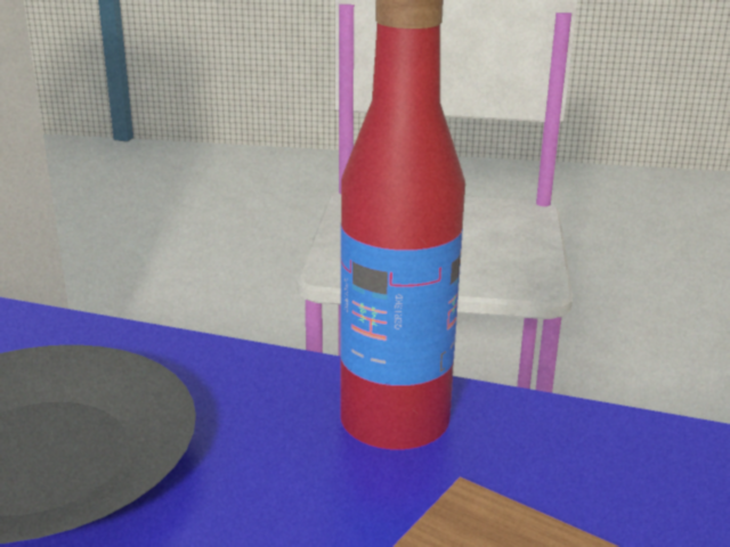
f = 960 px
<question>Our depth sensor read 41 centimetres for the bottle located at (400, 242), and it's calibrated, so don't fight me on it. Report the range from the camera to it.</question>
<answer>41 centimetres.</answer>
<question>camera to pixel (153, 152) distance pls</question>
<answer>312.6 centimetres.</answer>
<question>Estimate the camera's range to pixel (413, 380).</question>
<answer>44.3 centimetres.</answer>
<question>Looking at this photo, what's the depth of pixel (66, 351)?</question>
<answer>50.4 centimetres.</answer>
